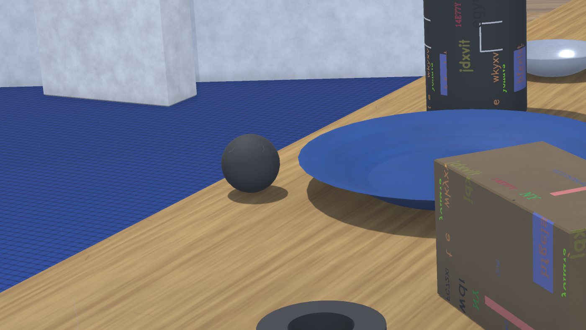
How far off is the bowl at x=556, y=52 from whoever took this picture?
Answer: Looks like 120.7cm.
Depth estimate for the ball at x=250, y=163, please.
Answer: It's 86.4cm away.
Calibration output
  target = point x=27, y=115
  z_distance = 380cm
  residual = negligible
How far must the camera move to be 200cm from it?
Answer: It works out to 180cm.
